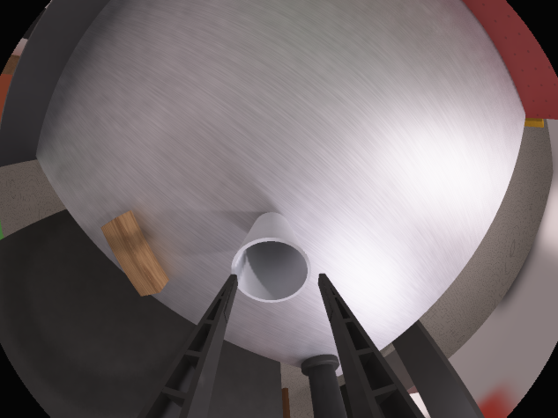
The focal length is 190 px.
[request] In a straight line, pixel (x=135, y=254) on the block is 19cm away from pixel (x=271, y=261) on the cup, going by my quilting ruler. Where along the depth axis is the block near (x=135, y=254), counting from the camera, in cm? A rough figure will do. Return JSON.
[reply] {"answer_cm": 21}
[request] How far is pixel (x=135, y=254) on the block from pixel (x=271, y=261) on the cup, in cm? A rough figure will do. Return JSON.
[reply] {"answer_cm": 19}
